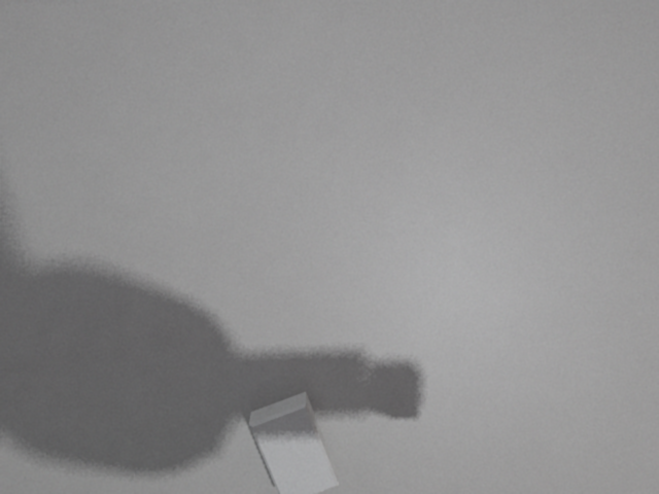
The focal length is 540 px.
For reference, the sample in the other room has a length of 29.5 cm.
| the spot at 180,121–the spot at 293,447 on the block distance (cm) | 12.3 |
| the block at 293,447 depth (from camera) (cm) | 19.8 |
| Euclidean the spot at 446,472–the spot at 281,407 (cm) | 7.3 |
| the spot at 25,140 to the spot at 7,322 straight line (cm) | 6.6 |
